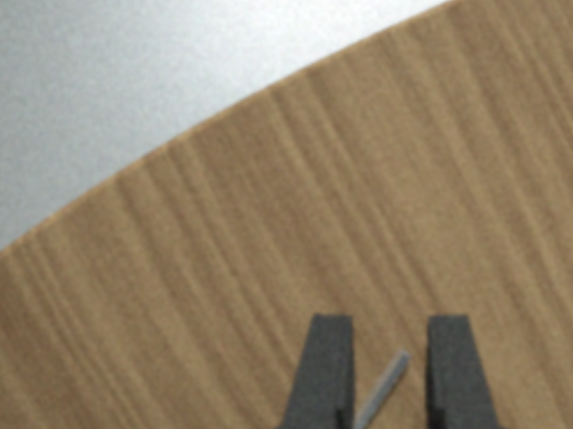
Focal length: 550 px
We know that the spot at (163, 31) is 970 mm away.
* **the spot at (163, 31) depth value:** 970 mm
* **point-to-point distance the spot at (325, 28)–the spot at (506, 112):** 892 mm
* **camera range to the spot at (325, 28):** 968 mm
